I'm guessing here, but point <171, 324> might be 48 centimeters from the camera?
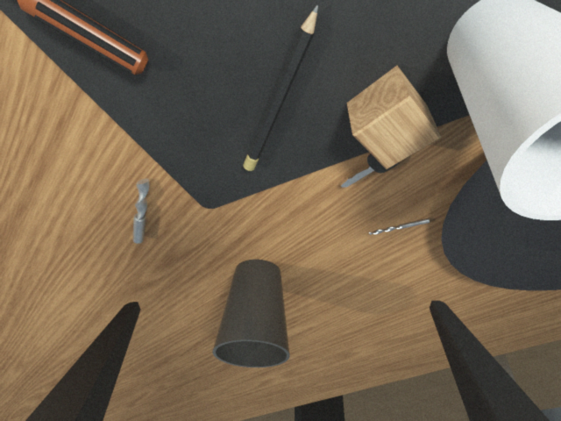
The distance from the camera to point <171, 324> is 51 centimeters.
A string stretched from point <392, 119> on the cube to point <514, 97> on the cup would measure 7.1 centimeters.
